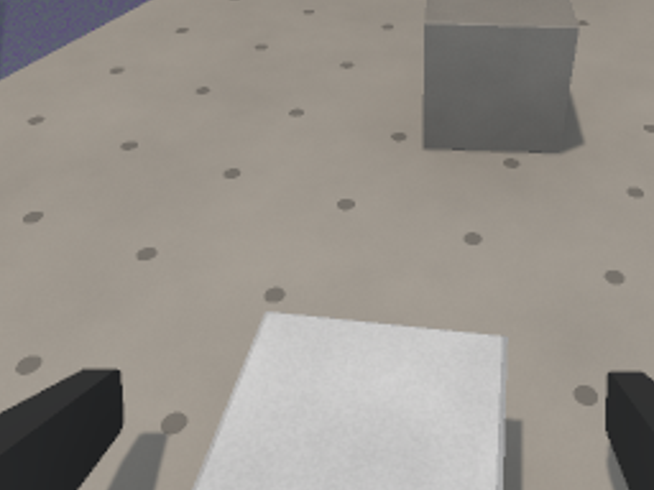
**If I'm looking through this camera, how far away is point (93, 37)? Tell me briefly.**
That's 32.7 cm.

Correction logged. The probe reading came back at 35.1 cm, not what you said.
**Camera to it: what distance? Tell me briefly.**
That's 35.1 cm.

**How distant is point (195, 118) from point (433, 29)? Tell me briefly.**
Straight line: 10.9 cm.

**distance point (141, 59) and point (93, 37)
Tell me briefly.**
3.9 cm

